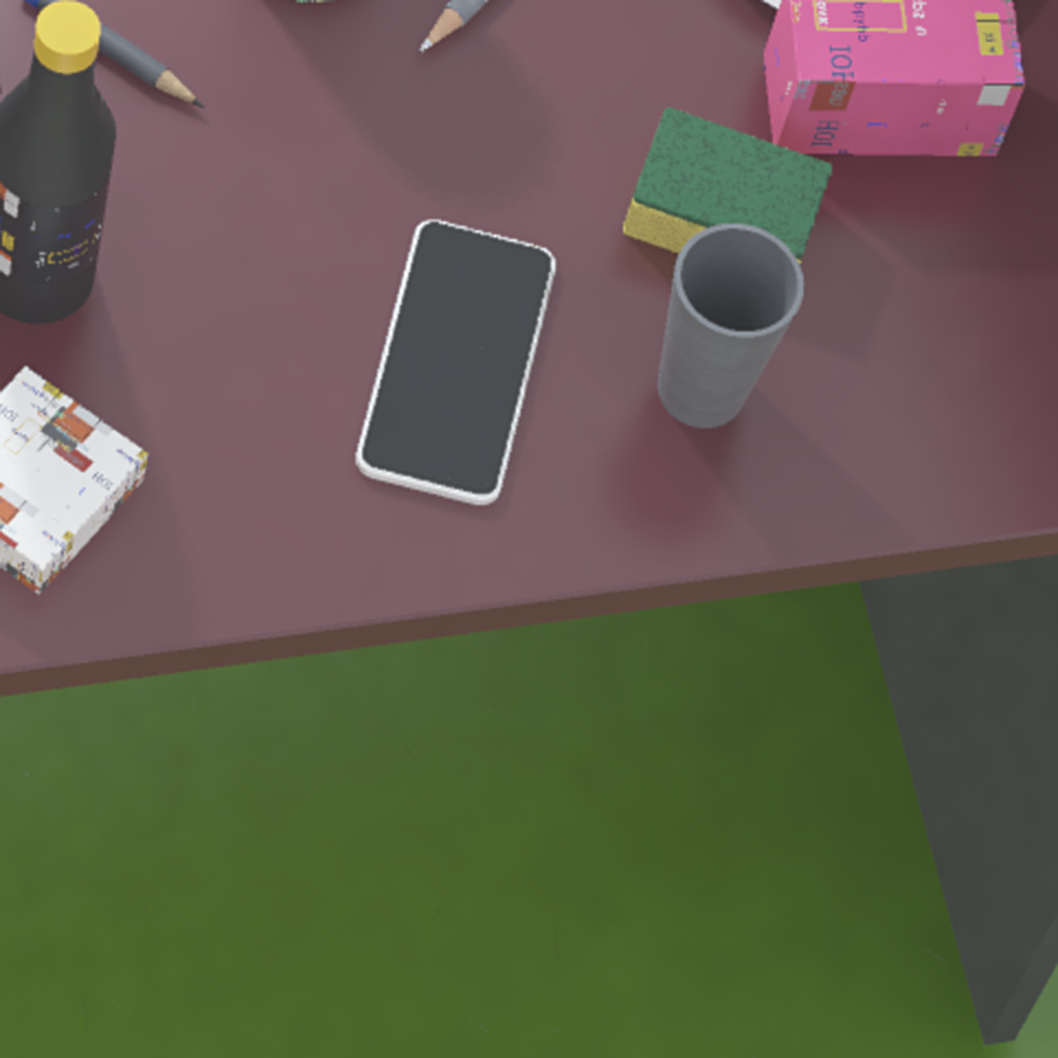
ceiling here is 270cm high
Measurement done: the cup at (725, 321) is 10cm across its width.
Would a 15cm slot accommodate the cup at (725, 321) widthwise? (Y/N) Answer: Y.
